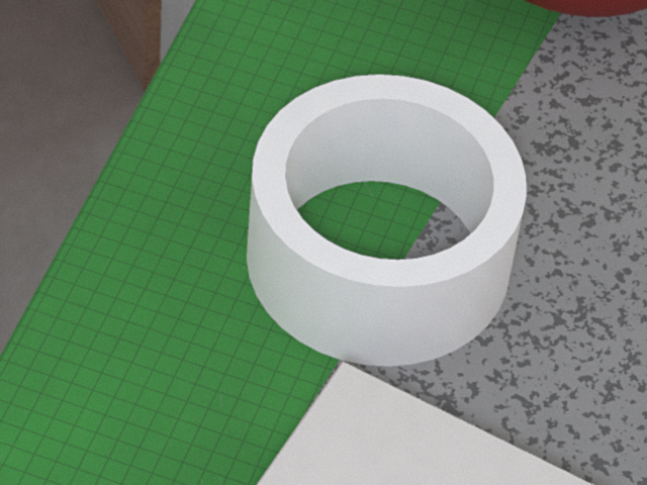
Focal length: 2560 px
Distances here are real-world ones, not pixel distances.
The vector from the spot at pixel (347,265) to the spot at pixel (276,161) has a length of 5.3 cm.
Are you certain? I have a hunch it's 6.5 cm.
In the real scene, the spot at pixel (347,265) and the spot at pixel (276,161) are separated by 5.3 cm, point to point.
